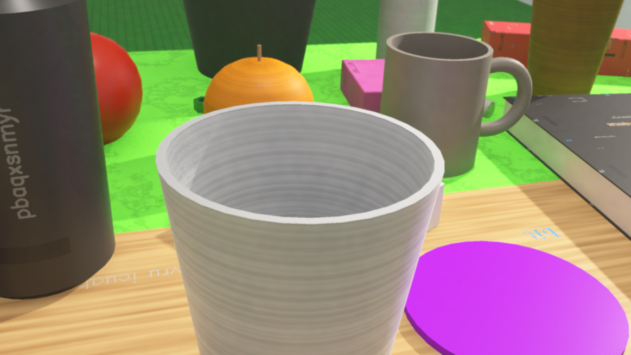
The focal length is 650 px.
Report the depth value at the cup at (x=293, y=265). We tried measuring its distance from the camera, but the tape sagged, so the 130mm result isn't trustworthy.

about 173mm

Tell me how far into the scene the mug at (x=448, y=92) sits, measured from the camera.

about 400mm

